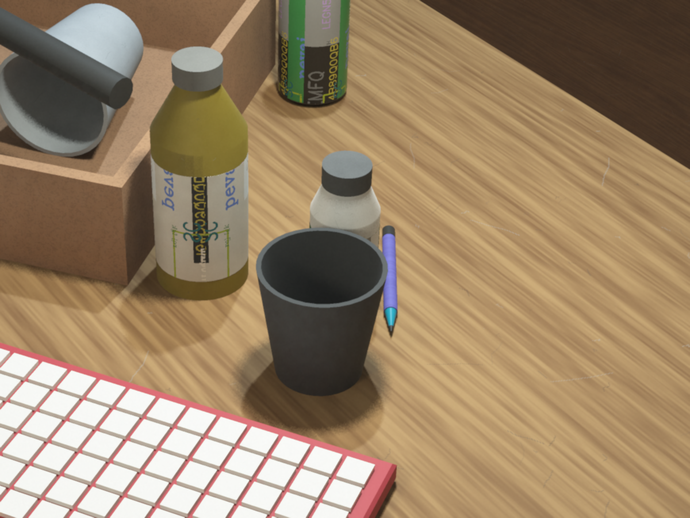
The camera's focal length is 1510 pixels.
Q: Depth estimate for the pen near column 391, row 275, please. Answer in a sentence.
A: It's roughly 96.6 cm from the lens.
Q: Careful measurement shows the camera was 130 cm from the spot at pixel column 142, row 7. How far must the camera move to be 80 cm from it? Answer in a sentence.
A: It works out to 50 cm.
